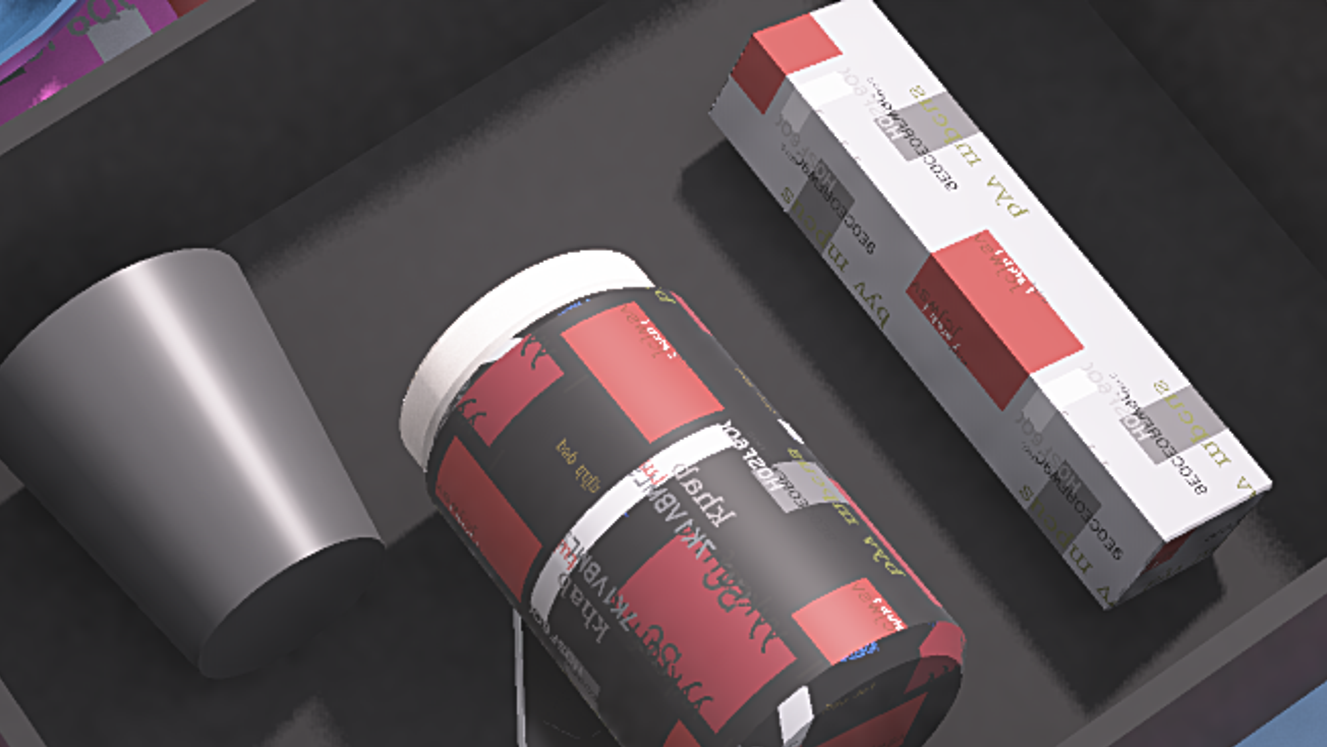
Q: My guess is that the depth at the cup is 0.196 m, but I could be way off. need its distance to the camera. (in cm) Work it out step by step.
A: True size ~ 7.3 cm
Opposite edges: (71, 533), (310, 404)
Apparent size = sqrt((310 - 71)**2 + (533 - 404)**2) = 272 px
Focal length ~ 3480 px
Distance = focal length * true size / apparent size = 3480 * 7.3 / 272 = 93.4 cm
